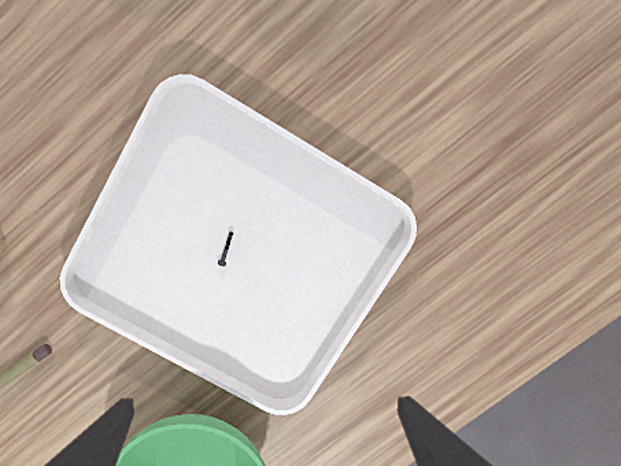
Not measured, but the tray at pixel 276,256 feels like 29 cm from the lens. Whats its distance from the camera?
Depth: 32.4 cm.
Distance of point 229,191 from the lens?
31.4 cm, roughly.
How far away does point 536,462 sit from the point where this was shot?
It's about 69.9 cm away.
